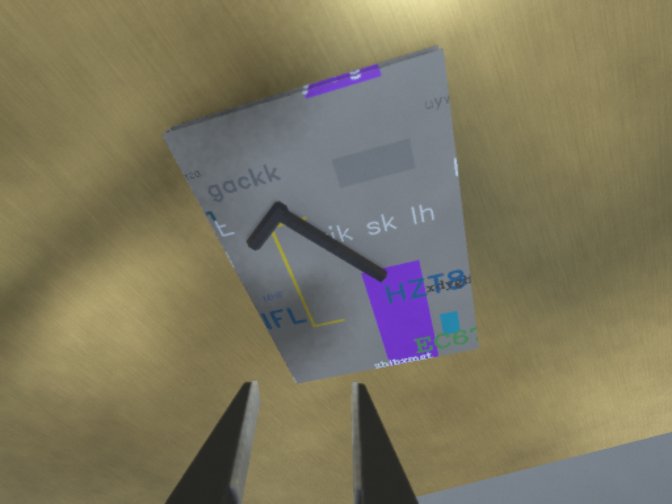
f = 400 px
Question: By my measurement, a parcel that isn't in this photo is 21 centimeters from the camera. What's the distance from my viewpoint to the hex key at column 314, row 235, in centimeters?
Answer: 19

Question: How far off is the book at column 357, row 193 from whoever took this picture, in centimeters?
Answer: 18.5

